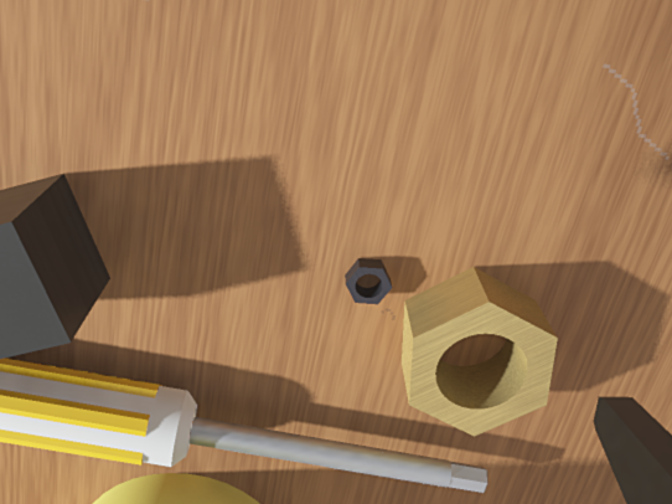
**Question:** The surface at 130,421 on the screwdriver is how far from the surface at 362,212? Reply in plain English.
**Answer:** approx 2.9 inches

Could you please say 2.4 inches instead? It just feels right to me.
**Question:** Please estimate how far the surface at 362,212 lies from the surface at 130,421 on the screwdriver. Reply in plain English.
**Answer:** I get 2.9 inches.

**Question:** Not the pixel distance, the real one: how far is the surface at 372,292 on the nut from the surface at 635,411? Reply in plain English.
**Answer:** It comes to 3.2 inches.

